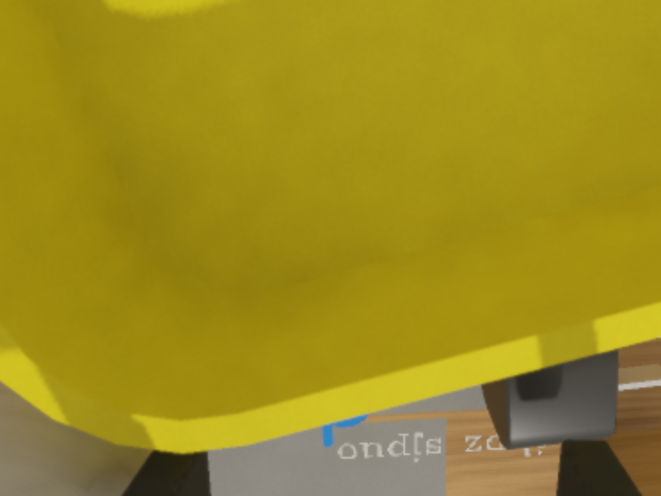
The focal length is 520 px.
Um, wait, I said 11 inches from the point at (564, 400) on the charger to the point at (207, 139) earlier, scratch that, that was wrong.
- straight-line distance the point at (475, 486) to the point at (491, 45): 4.7 inches.
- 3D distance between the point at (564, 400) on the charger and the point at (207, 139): 3.7 inches.
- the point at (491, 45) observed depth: 4.1 inches.
